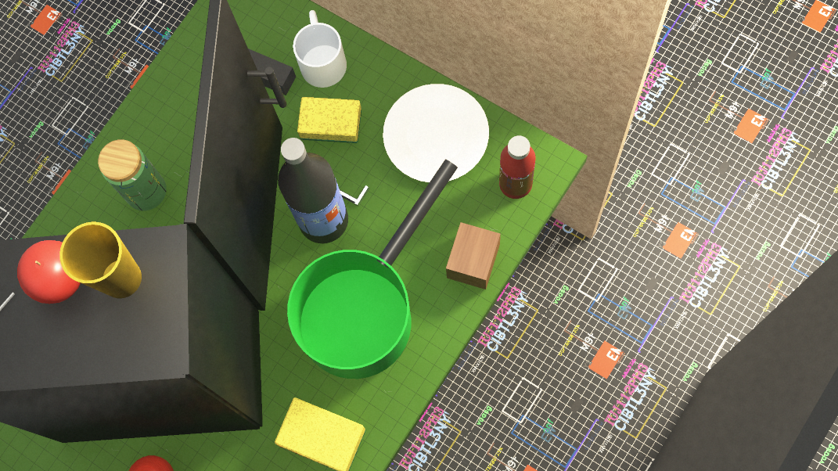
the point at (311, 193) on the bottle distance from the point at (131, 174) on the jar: 28 cm
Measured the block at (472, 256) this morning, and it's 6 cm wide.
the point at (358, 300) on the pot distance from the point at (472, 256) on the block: 18 cm
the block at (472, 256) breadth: 6 cm
